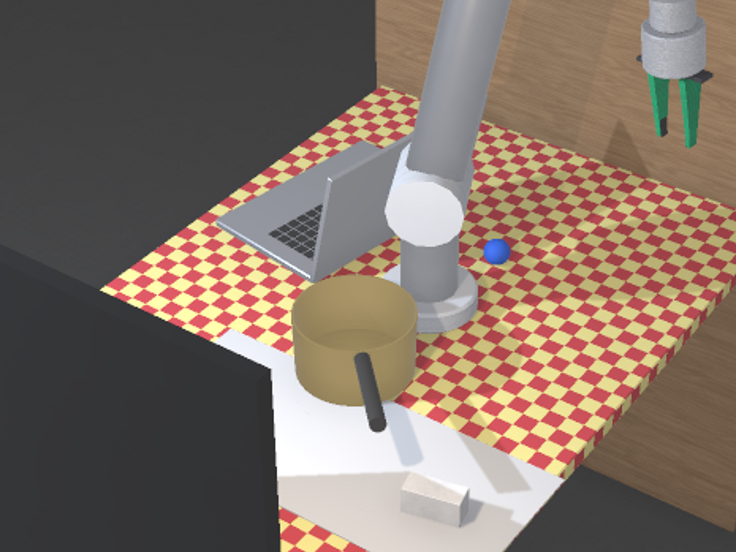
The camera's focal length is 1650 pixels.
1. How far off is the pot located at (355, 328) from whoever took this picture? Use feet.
7.7 ft.
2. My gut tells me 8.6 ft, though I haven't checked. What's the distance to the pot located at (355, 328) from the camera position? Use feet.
7.7 ft.
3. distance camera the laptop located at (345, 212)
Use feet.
7.8 ft.
